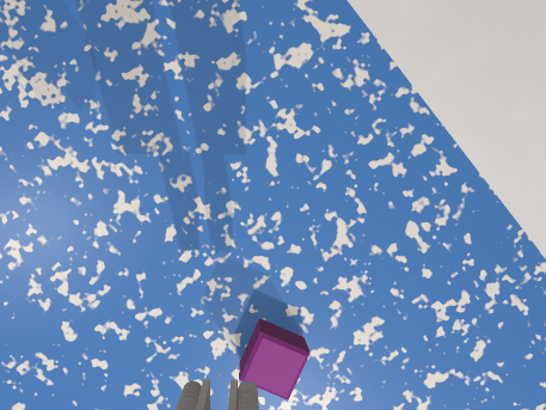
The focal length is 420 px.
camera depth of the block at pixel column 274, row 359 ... 15.2cm.
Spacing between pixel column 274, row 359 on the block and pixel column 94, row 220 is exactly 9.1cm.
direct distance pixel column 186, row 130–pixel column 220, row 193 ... 2.8cm.
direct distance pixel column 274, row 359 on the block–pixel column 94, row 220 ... 9.1cm.
